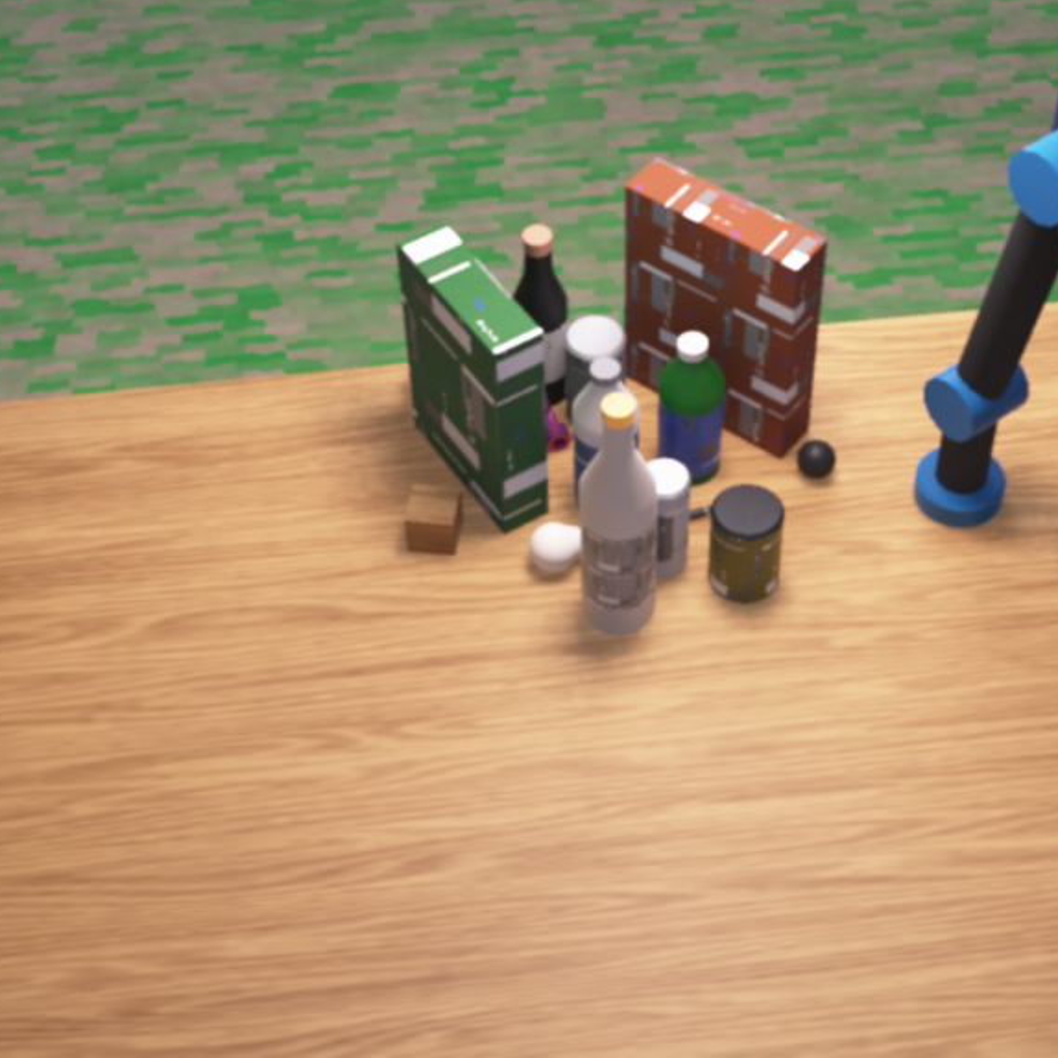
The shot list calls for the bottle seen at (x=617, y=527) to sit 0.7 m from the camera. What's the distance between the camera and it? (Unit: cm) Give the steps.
Actual size ≈ 7.3 cm
Edges: (580, 514), (656, 514)
Apparent size = 656 - 580 = 76 px
Focal length ≈ 2180 px
Depth = focal length * actual size / apparent size = 2180 * 7.3 / 76 = 209.4 cm
